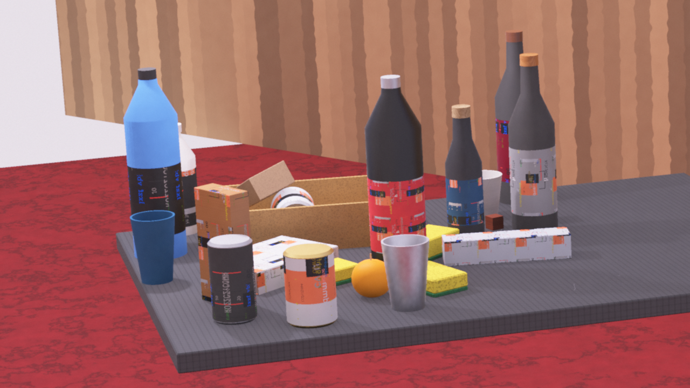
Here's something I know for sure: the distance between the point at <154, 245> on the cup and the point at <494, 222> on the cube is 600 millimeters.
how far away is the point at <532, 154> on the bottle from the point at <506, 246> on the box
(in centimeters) 19 centimeters
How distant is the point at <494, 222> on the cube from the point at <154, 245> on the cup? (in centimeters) 60 centimeters
